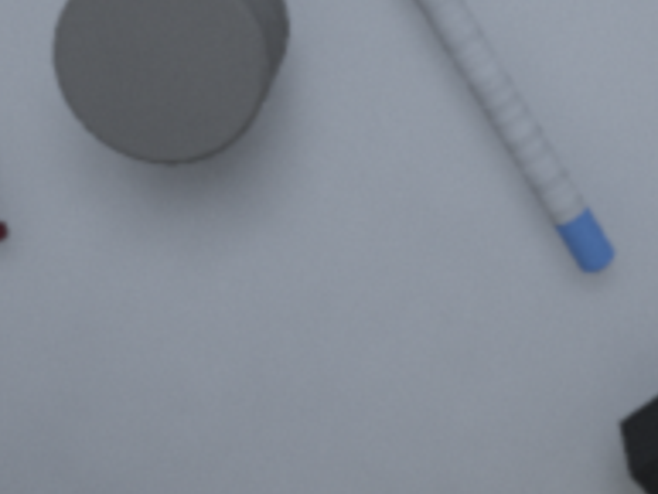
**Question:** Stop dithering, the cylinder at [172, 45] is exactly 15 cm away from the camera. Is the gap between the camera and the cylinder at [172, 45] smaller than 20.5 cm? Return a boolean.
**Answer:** True

